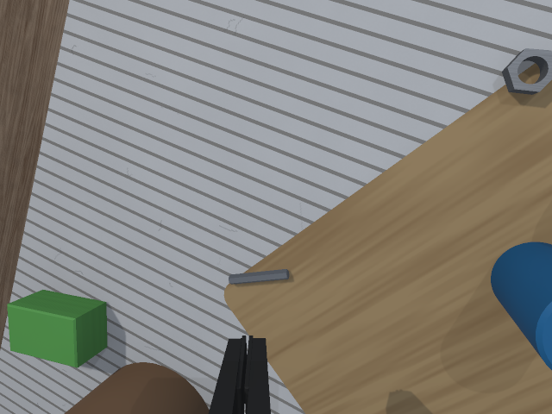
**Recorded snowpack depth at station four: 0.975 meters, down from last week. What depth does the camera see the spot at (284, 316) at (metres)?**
0.207

